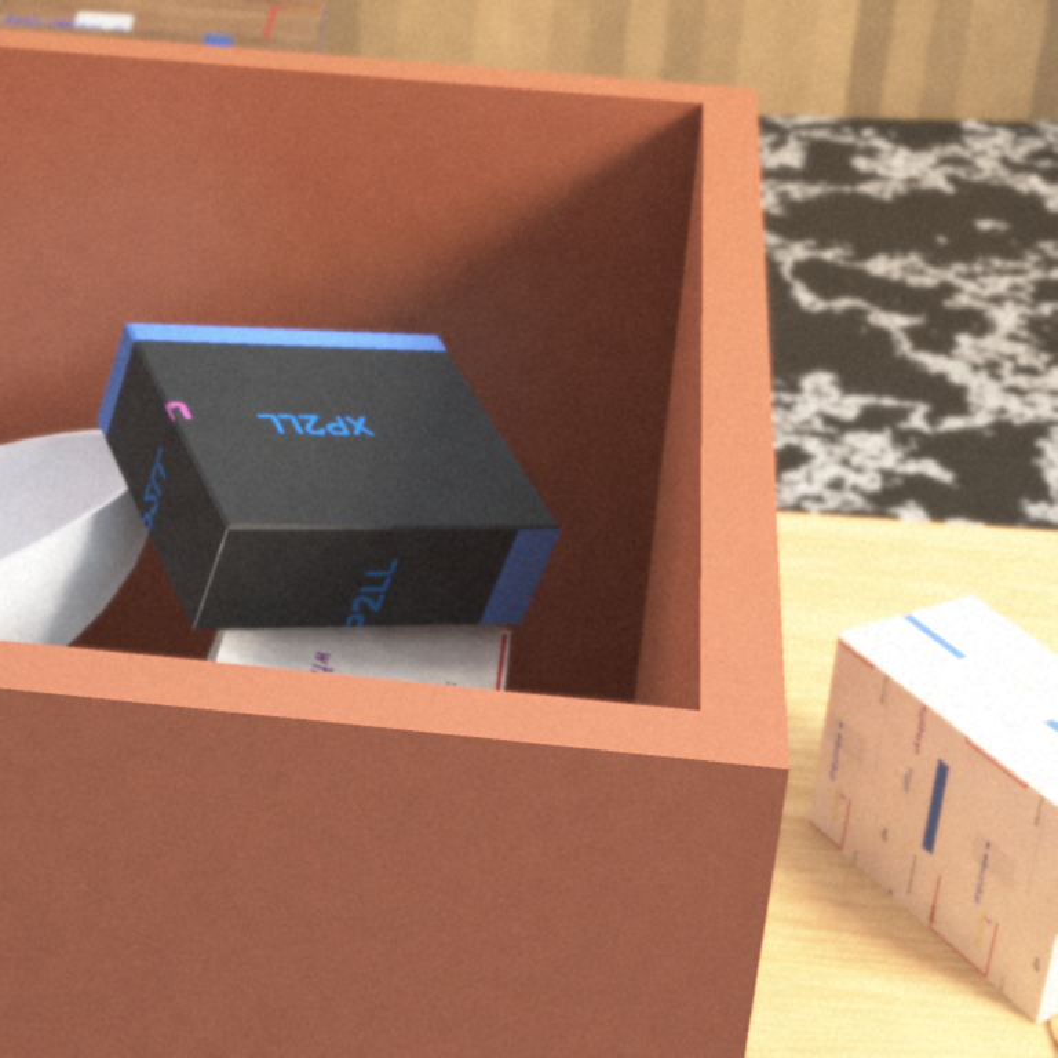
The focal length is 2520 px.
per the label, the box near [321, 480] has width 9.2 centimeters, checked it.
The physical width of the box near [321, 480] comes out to 9.2 centimeters.
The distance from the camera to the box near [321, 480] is 55 centimeters.
